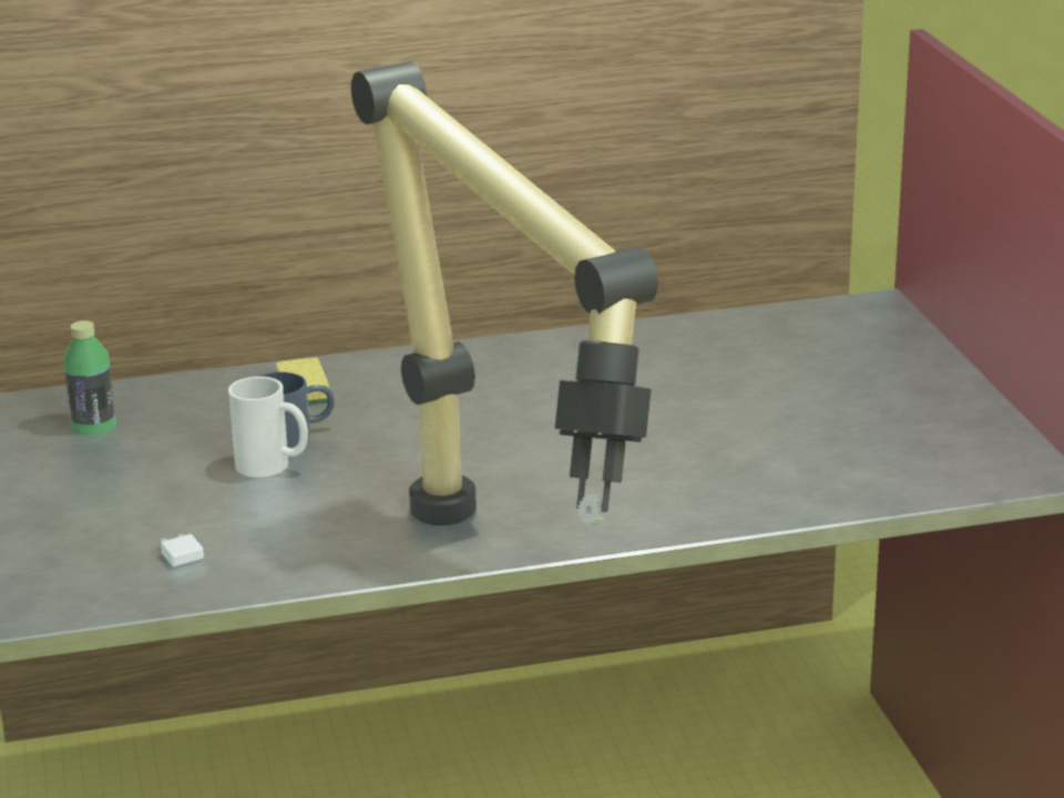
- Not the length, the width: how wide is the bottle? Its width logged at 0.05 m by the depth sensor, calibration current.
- 0.05 m
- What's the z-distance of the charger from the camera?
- approximately 2.24 m
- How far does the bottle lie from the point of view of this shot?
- approximately 2.48 m
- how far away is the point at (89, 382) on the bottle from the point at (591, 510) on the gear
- approximately 0.71 m
